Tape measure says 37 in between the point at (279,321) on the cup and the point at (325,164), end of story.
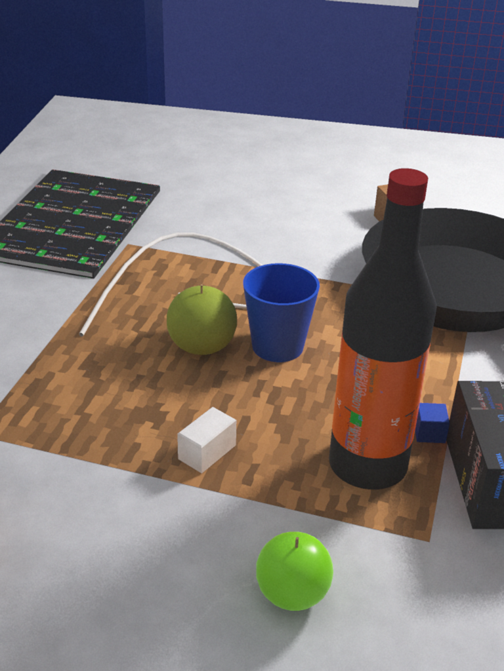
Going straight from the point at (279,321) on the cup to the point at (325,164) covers 37 in.
